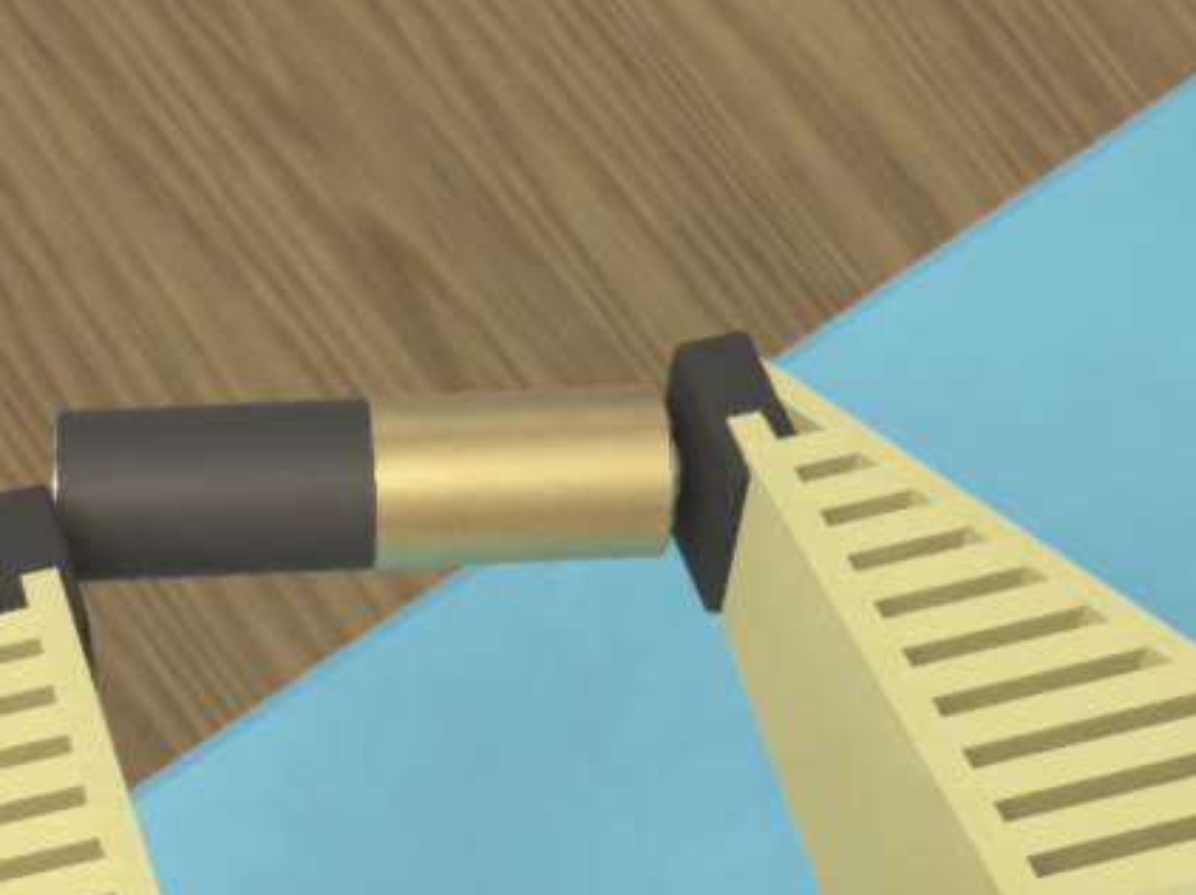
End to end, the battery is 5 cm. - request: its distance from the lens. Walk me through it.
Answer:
Real size = 5.0 cm, as given
Edges: (55, 497), (680, 469)
Size in pixels = √((680 − 55)² + (497 − 469)²) = 626 px
Focal length ≈ 2910 px
Depth = focal length × real size / size in pixels = 2910 × 5.0 / 626 = 23.2 cm
